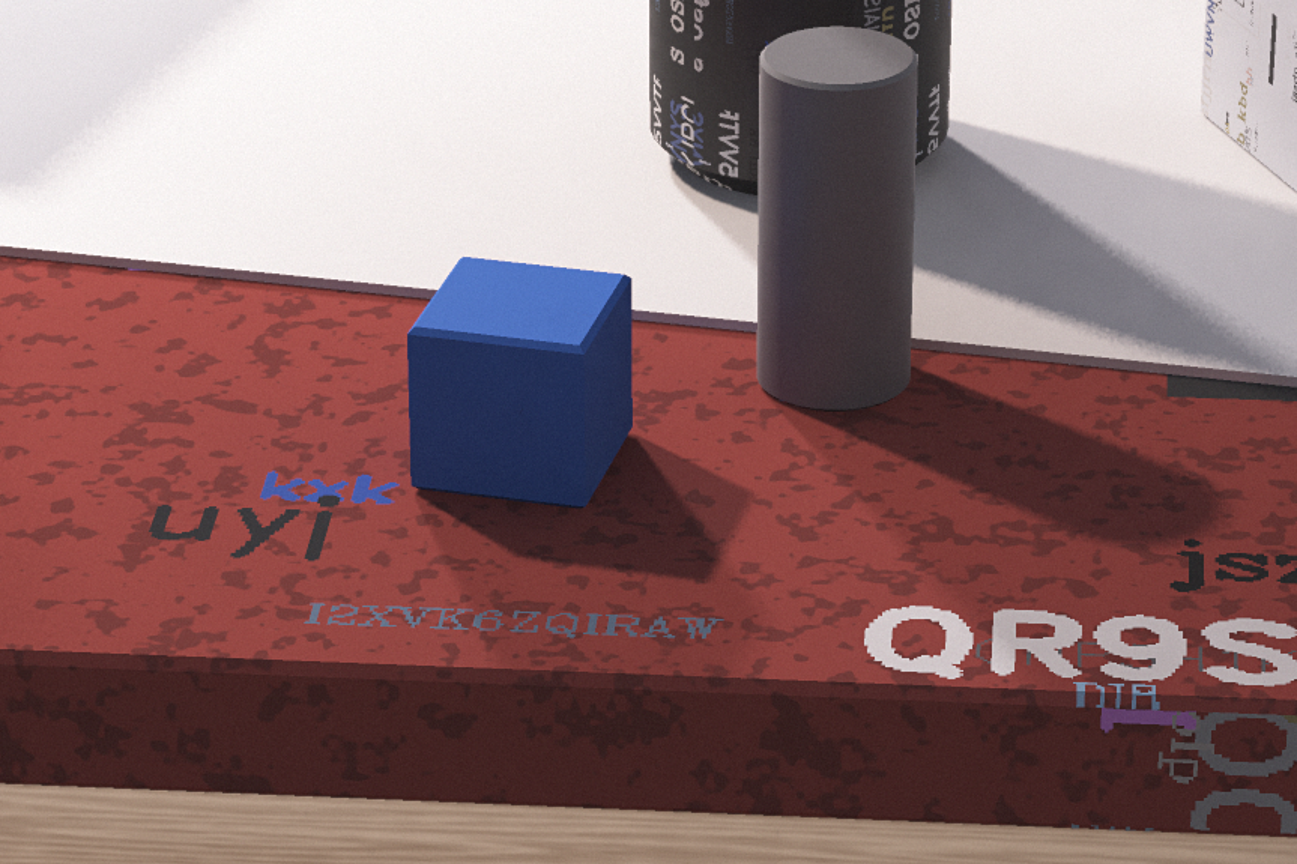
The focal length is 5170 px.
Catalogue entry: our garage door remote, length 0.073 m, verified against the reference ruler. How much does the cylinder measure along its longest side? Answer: The true length of the cylinder, not its pixel size, is 0.073 m.
